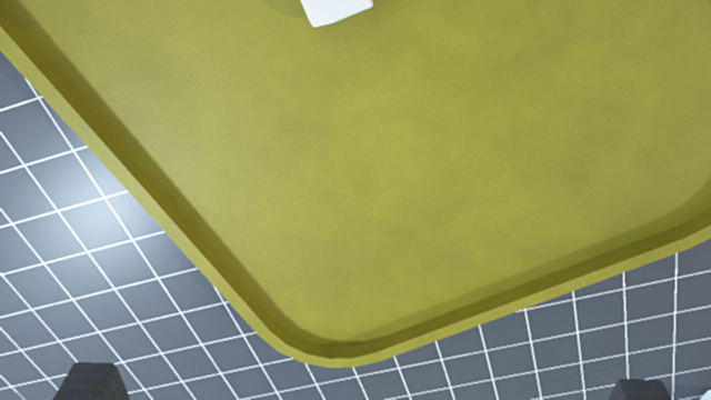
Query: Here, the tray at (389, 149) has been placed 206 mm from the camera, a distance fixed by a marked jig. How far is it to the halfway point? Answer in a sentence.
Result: It works out to 103 mm.
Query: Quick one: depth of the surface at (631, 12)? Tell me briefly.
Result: 178 mm from the camera.
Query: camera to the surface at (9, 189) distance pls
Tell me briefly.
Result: 221 mm.
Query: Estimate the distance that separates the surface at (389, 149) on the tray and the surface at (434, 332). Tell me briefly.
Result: Straight line: 99 mm.
